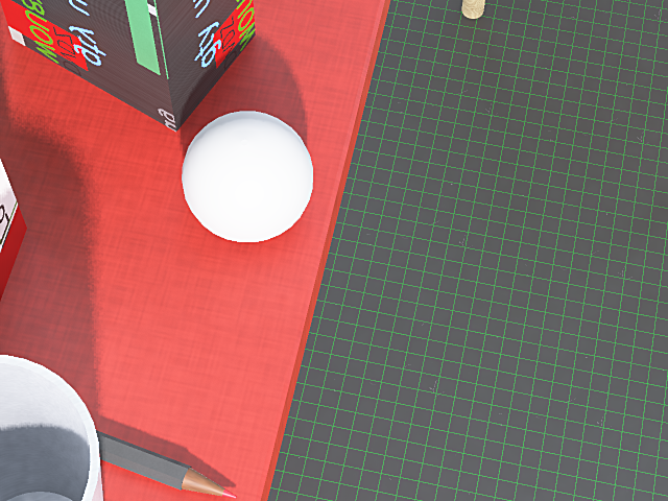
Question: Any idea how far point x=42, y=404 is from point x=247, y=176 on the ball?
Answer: Approximately 13.6 cm.

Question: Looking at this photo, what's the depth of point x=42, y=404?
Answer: 50.8 cm, roughly.

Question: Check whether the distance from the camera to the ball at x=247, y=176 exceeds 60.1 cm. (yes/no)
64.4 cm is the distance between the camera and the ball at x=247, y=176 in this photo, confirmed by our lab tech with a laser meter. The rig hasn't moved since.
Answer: yes

